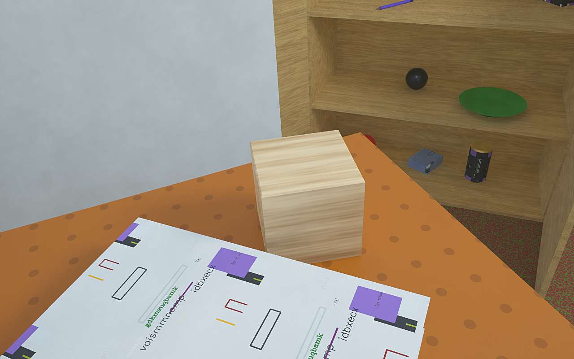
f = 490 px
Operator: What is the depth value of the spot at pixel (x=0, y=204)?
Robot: 0.591 m
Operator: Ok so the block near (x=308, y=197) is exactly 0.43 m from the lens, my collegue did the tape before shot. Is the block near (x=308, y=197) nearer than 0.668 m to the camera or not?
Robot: yes
